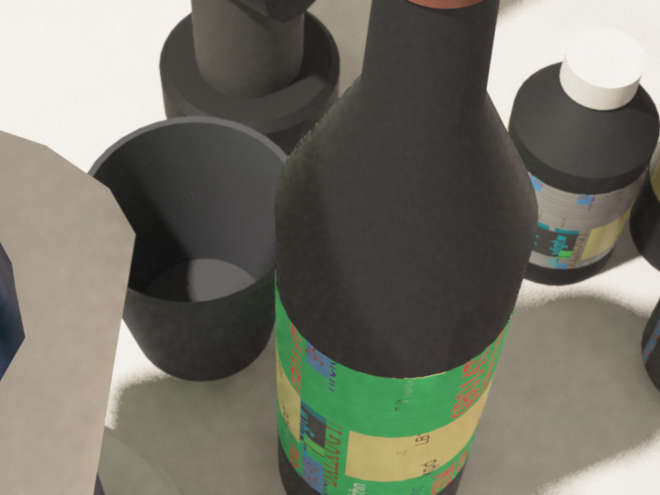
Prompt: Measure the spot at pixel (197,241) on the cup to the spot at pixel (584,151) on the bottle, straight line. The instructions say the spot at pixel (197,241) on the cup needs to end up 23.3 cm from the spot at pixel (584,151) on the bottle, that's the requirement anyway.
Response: Approximately 17.2 cm

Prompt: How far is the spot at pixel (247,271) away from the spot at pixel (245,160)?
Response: Approximately 6.7 cm

